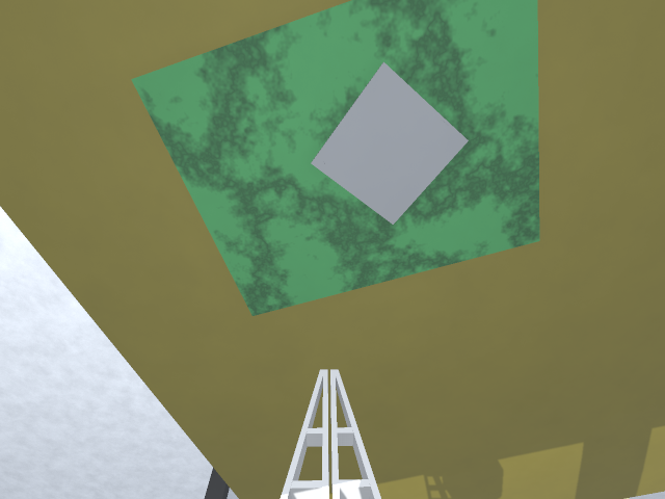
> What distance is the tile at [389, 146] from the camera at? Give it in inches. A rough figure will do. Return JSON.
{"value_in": 10}
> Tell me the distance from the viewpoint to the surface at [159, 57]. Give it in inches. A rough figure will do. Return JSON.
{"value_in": 9}
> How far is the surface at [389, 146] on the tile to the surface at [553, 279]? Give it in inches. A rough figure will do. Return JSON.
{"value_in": 9}
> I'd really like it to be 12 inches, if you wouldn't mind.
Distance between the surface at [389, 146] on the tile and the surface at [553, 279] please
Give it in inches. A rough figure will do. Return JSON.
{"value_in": 9}
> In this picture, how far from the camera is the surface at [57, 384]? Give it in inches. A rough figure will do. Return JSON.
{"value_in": 48}
